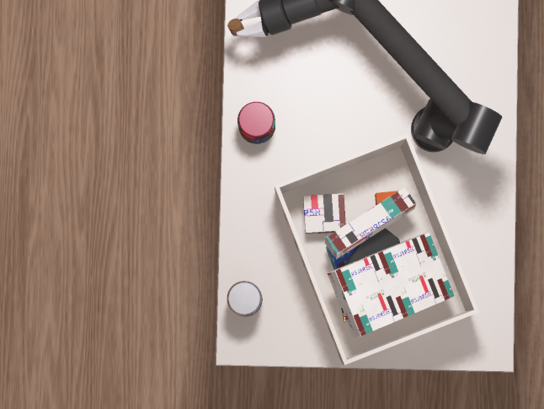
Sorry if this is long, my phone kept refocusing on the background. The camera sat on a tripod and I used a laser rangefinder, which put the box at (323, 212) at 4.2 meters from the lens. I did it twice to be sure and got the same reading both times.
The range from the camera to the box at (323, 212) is 4.2 meters.
